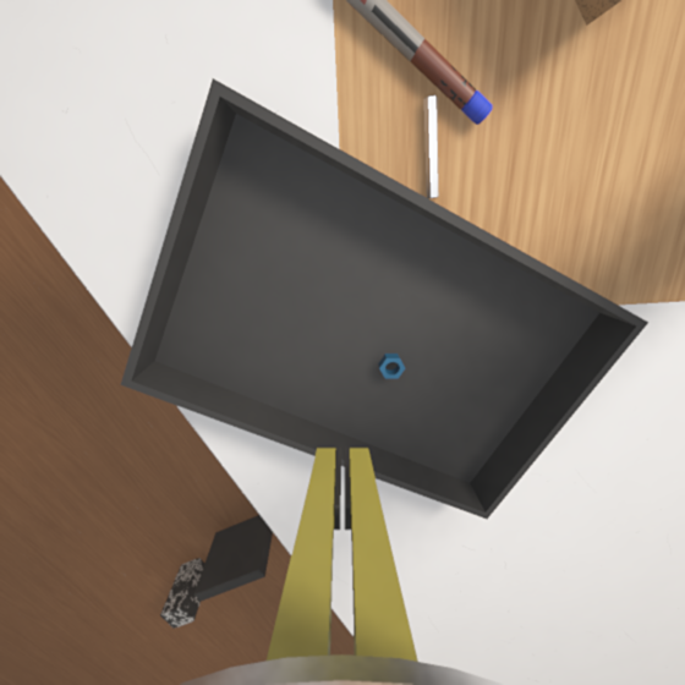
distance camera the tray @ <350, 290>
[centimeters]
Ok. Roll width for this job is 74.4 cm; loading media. ~23.3cm.
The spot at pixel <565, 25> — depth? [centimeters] ~18.8cm.
